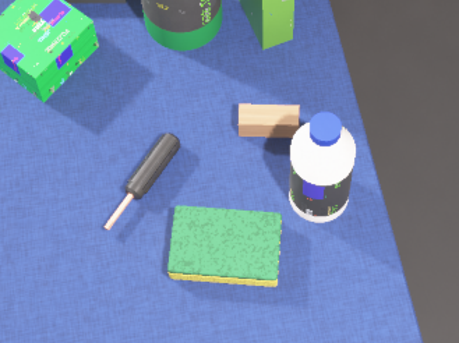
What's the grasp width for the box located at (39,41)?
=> roughly 0.098 m
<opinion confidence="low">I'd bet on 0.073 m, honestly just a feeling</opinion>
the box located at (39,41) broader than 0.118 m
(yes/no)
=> No
